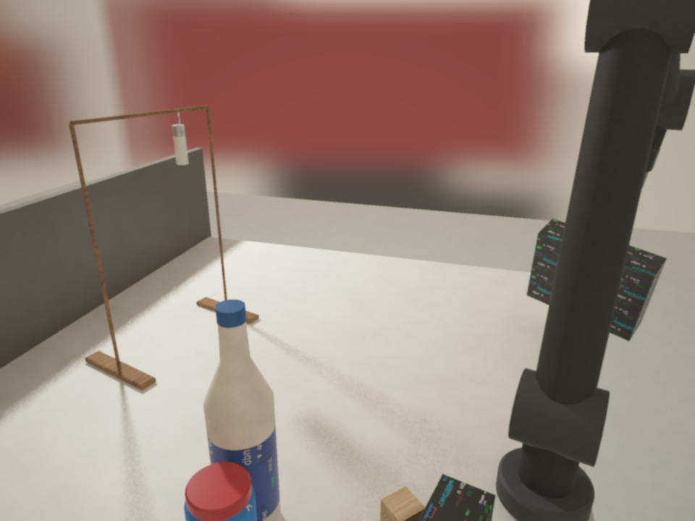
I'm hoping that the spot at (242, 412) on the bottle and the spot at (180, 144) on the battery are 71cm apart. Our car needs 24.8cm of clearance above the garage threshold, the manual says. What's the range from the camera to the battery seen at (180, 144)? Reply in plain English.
Roughly 92.1cm from the viewpoint.
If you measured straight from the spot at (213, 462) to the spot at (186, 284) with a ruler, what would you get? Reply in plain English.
Just about 76.4cm.
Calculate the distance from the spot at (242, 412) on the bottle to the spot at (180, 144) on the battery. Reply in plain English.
It comes to 57.1cm.
